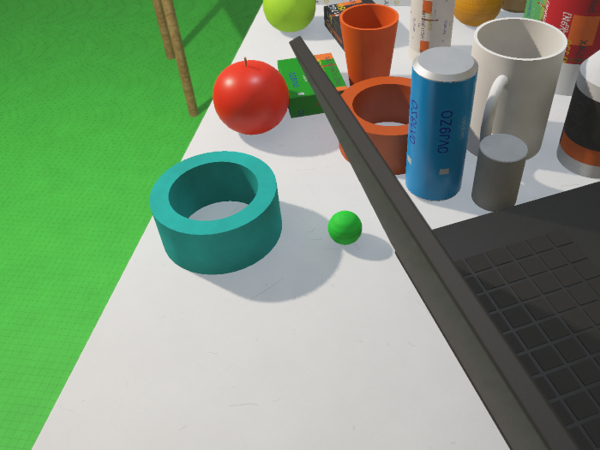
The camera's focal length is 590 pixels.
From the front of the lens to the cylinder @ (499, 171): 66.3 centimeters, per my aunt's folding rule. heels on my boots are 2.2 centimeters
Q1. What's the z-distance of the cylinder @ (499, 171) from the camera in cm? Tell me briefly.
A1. The range from the camera to the cylinder @ (499, 171) is 66.3 centimeters.

